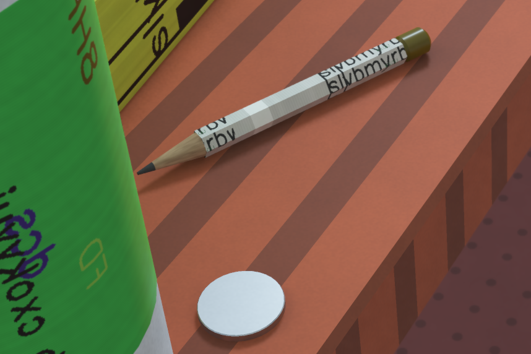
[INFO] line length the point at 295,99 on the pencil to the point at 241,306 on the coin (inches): 2.6
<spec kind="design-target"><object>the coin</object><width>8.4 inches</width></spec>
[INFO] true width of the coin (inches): 0.7
